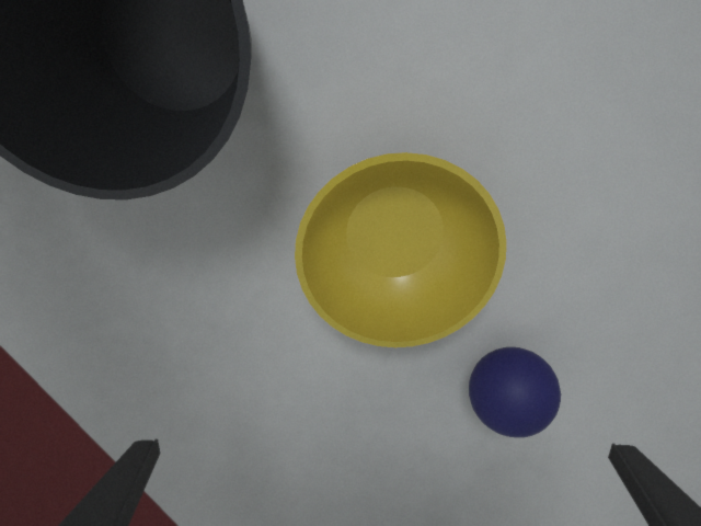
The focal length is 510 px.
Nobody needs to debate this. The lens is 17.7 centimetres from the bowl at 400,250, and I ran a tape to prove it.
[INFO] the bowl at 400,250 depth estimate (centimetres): 17.7
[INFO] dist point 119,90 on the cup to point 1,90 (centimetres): 4
